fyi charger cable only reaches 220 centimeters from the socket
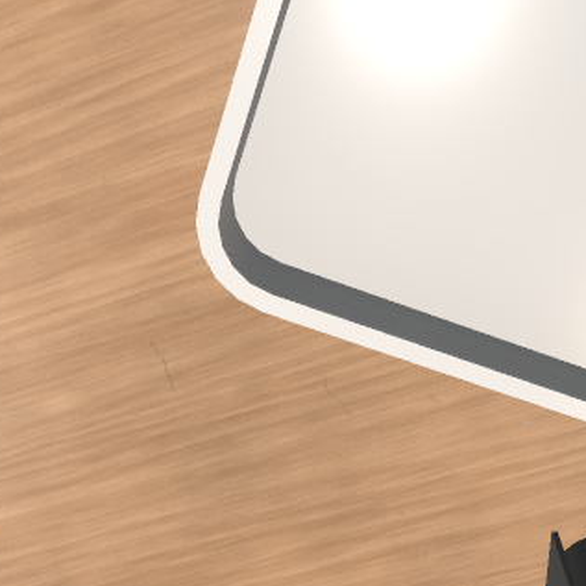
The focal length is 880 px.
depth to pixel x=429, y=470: 26.6 centimeters
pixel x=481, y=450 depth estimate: 26.2 centimeters
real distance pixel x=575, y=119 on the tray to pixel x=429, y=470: 11.3 centimeters
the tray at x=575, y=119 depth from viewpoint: 22.3 centimeters
